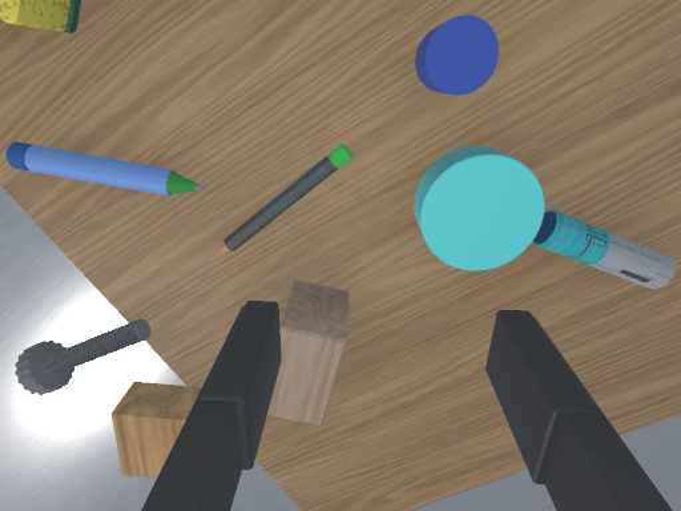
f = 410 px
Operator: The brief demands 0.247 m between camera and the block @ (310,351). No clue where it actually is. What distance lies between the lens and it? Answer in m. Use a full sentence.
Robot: Seen from the camera, the block @ (310,351) lies at a depth of 0.184 m.
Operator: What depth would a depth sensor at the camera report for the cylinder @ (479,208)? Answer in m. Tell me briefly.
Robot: The camera is separated from the cylinder @ (479,208) by 0.181 m.
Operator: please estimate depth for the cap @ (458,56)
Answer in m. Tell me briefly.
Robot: The camera is separated from the cap @ (458,56) by 0.152 m.
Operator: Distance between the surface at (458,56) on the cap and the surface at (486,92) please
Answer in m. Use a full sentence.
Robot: The surface at (458,56) on the cap and the surface at (486,92) are 0.037 m apart.
